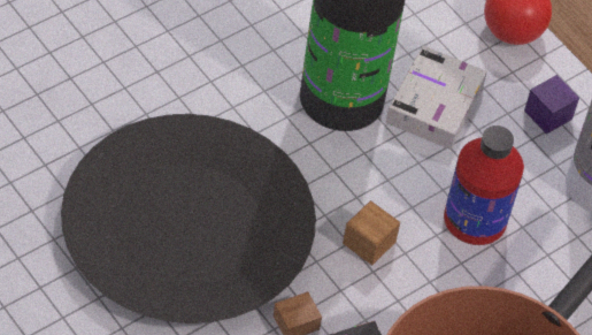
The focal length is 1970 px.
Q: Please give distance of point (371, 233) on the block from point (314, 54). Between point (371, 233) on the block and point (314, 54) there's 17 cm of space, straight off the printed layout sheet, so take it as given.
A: 17 cm
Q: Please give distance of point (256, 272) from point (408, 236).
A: 14 cm
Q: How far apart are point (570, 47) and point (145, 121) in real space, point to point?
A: 99 cm
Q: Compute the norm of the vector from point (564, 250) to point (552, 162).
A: 10 cm
